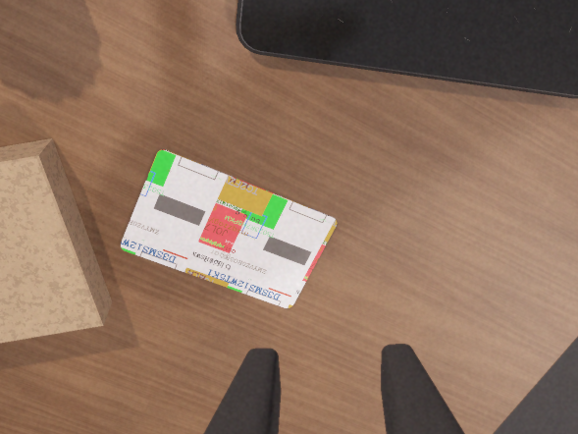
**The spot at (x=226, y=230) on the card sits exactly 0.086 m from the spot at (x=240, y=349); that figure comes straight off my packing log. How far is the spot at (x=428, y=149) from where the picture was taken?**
The camera is 0.382 m from the spot at (x=428, y=149).

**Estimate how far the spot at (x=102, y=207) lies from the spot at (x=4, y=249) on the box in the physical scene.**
Straight line: 0.054 m.

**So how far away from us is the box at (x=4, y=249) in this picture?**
It's 0.376 m away.

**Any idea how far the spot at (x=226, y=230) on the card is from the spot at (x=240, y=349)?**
0.086 m

